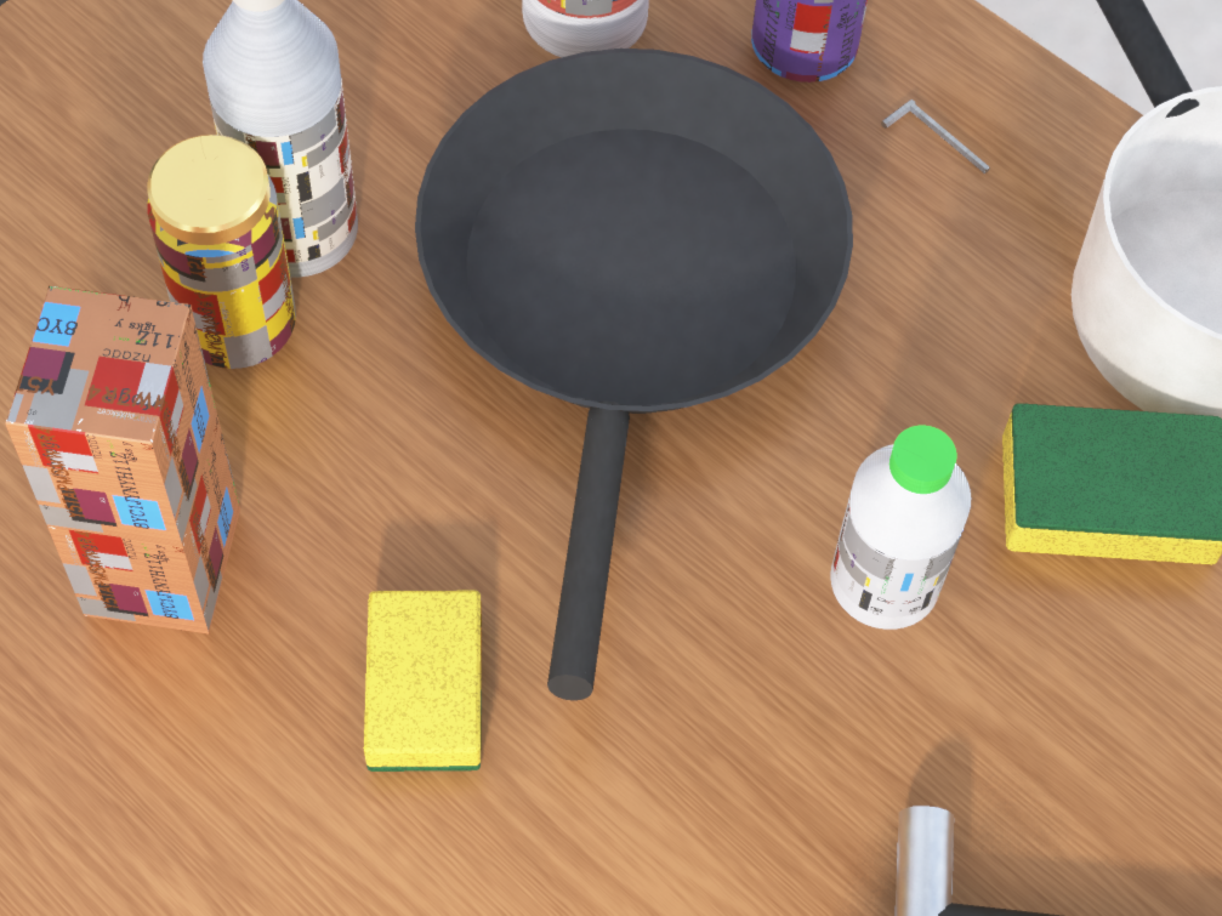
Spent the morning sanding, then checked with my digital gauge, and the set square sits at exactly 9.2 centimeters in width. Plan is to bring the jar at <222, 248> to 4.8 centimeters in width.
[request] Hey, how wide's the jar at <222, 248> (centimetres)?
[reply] It measures about 6.3 centimeters.
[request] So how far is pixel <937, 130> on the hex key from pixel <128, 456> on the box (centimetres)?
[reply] Approximately 55.3 centimeters.
